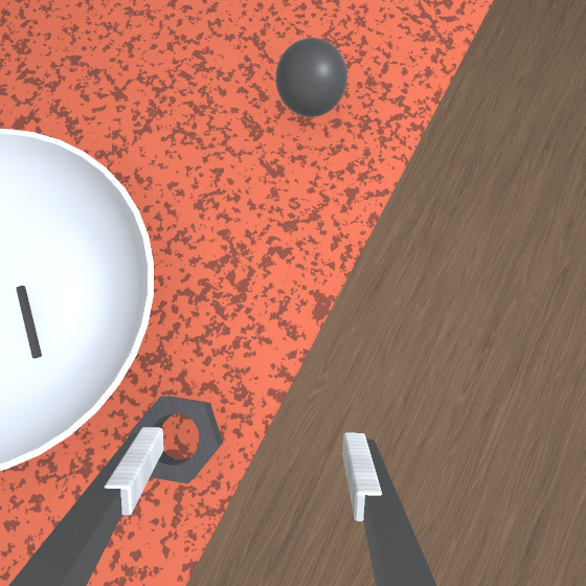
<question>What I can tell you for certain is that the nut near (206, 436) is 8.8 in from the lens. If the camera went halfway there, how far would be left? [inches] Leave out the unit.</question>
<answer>4.4</answer>
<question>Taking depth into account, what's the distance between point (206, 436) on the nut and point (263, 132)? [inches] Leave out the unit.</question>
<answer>7.3</answer>
